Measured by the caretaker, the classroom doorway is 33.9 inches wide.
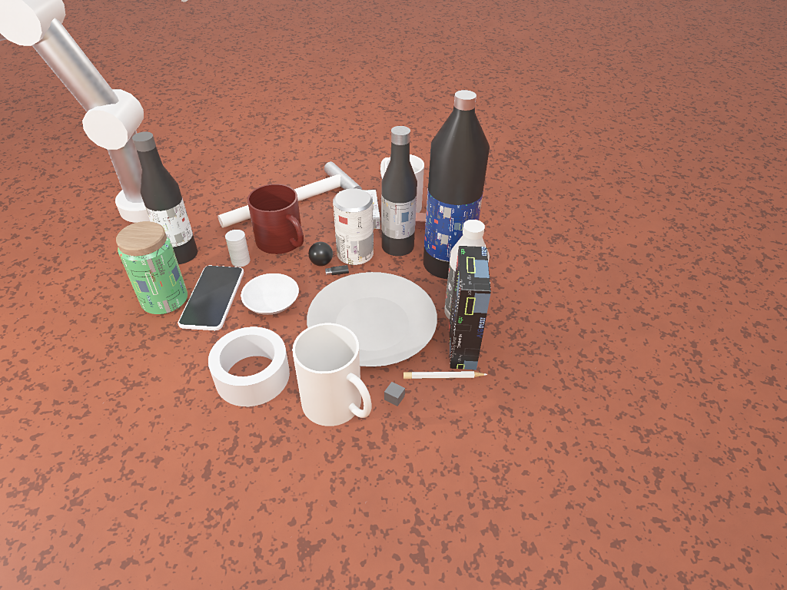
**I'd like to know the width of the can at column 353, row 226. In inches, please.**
2.5 inches

